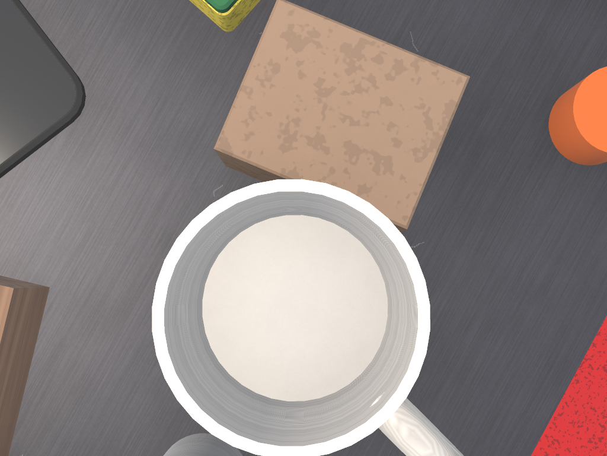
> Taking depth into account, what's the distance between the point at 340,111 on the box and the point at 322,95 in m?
I'd say 0.007 meters.
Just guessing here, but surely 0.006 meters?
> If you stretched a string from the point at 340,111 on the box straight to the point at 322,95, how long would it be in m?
My estimate is 0.007 meters.
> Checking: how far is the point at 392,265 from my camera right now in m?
I'd say 0.291 meters.
